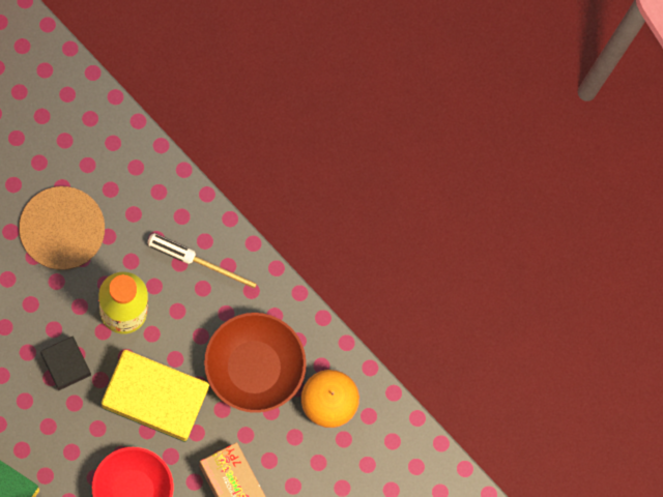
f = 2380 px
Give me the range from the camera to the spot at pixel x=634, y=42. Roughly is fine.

Depth: 360 cm.

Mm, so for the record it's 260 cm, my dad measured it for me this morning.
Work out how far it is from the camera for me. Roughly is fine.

The camera is 260 cm from the spot at pixel x=634, y=42.

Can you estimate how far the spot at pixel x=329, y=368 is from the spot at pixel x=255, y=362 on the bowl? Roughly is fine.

It comes to 6 cm.

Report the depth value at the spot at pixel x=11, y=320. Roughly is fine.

That's 197 cm.

